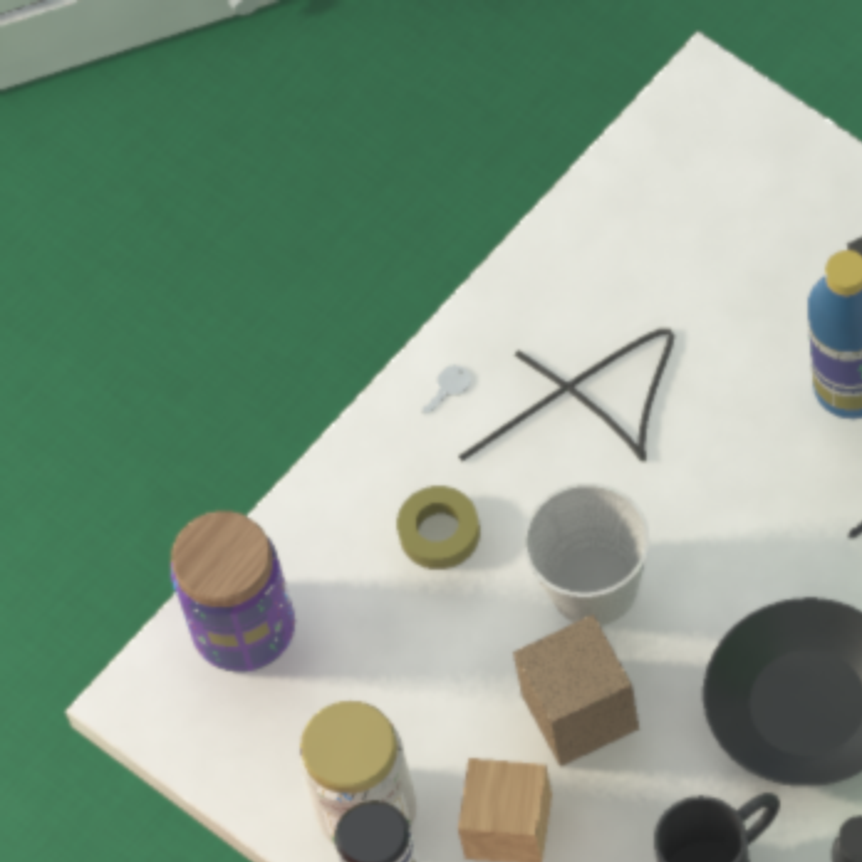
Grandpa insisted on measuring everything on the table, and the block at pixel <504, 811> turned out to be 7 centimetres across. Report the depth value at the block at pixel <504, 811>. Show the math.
Actual size ≈ 7.0 cm, as given
Endpoints: (462, 807), (549, 815)
Size in pixels = sqrt((549 - 462)^2 + (815 - 807)^2) = 87 px
Focal length ≈ 5270 px
Depth = focal length * actual size / size in pixels = 5270 * 7.0 / 87 = 424.0 cm
